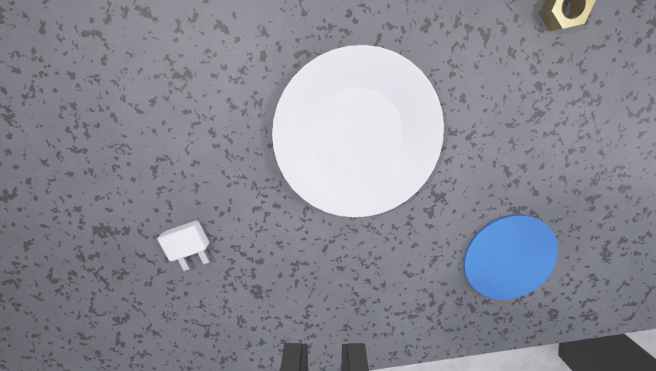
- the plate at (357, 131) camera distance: 0.316 m
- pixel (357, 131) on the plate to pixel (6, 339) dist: 0.447 m
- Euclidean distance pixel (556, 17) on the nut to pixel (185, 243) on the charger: 0.389 m
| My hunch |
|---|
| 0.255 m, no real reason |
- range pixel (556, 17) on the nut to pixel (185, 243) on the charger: 0.389 m
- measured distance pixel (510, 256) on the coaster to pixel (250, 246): 0.28 m
